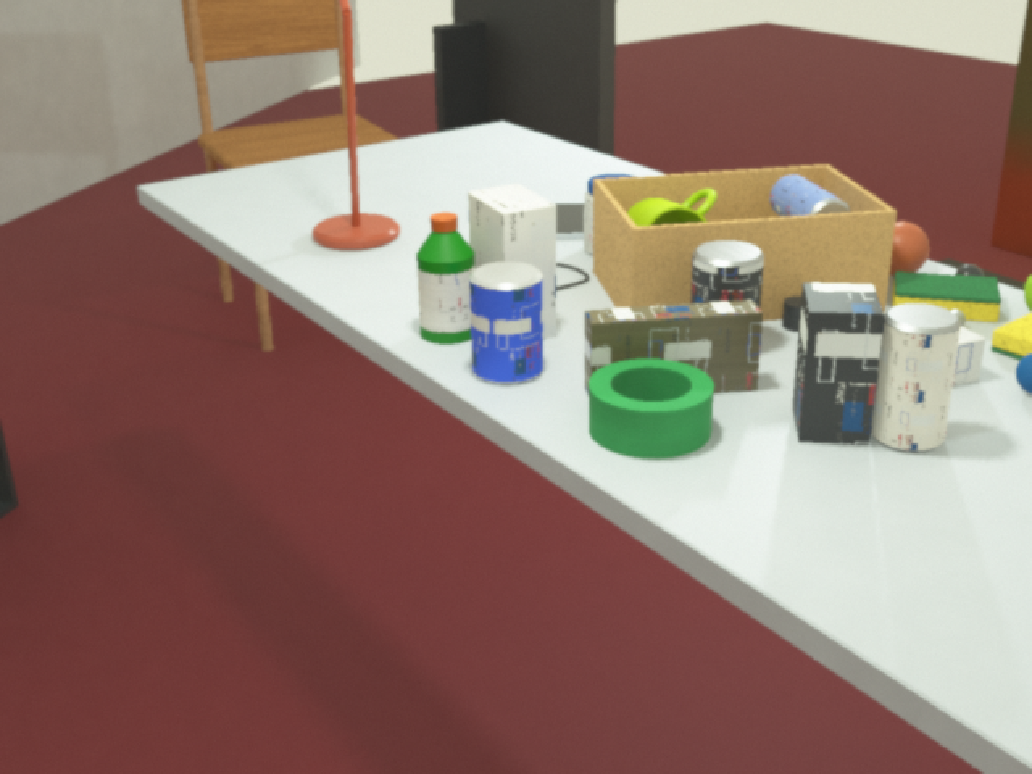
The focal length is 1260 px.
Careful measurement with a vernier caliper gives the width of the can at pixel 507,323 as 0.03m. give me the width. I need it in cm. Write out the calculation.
True size ≈ 3.0 cm (as stated)
There's nothing to calculate: the width is 3.0 cm.
